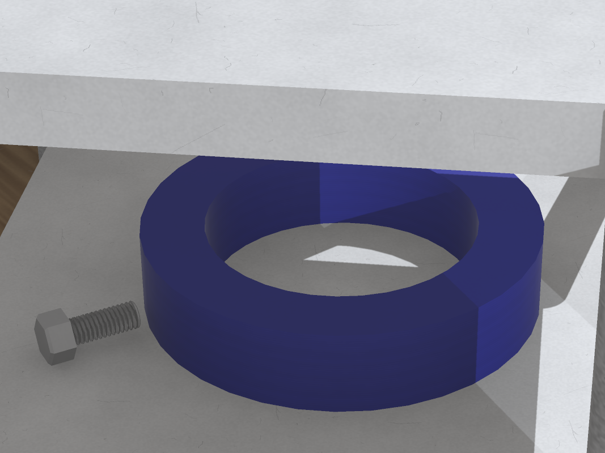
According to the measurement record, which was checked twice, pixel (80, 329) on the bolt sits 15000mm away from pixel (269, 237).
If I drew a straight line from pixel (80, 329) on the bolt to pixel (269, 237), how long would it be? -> I think there's been a mix-up: it looks like 78mm, not 15000mm.
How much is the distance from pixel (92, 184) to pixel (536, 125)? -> About 291mm
